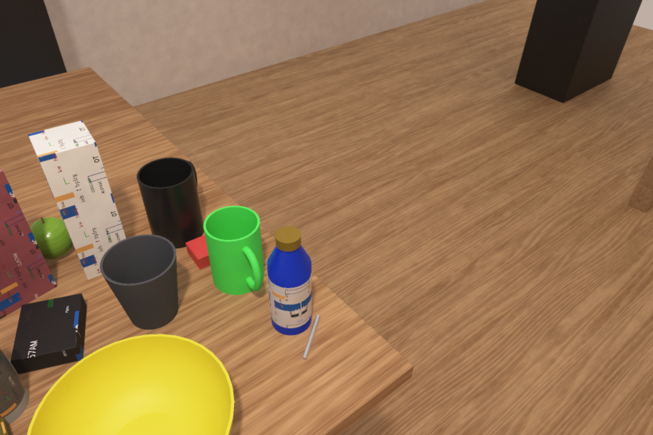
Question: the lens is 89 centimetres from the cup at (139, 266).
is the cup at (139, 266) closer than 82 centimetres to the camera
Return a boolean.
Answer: False

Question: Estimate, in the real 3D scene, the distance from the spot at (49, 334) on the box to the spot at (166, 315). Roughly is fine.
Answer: 18 centimetres.

